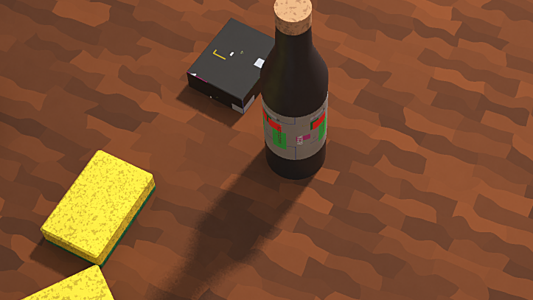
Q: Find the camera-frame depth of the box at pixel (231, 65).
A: 0.953 m.
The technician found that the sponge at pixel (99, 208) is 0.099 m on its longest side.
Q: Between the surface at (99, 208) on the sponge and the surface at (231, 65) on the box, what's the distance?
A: 0.199 m.
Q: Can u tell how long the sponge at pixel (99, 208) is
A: 0.099 m.
